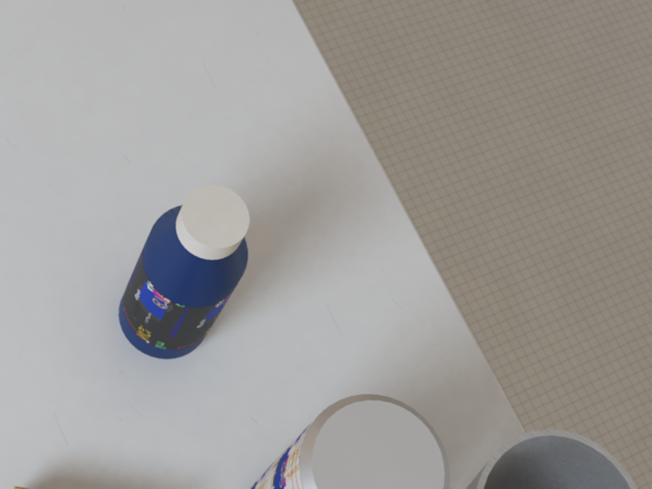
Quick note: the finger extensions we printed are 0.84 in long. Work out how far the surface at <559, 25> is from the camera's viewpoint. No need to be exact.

approximately 75 in

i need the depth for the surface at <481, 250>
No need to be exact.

approximately 68 in

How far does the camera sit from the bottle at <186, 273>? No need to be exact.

approximately 25 in

